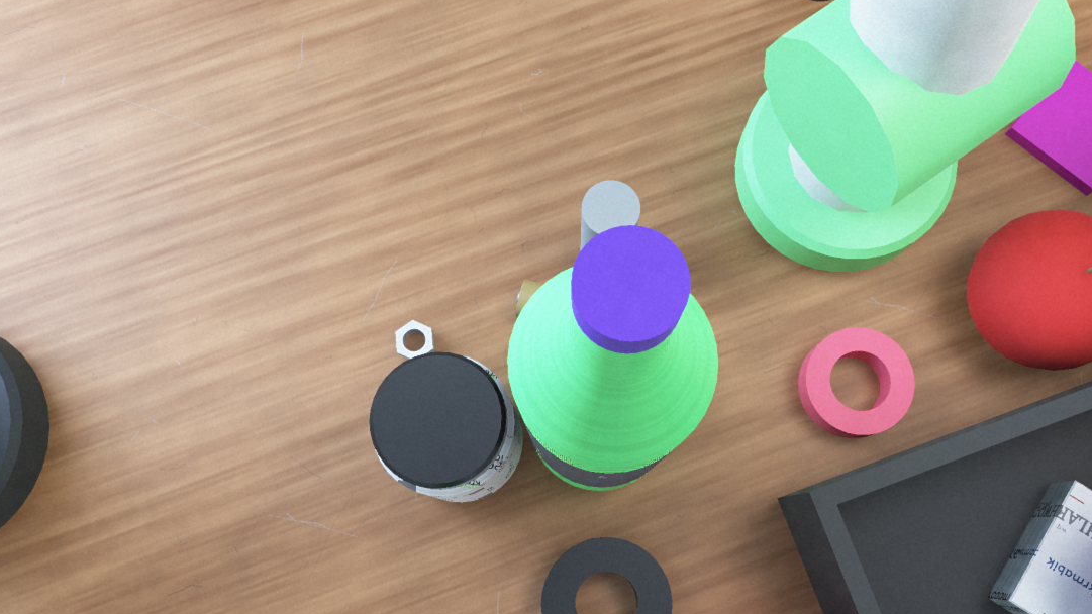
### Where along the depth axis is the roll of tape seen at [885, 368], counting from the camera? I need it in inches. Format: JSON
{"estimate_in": 21.2}

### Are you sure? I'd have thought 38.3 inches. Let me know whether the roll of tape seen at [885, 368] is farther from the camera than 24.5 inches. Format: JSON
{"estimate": false}

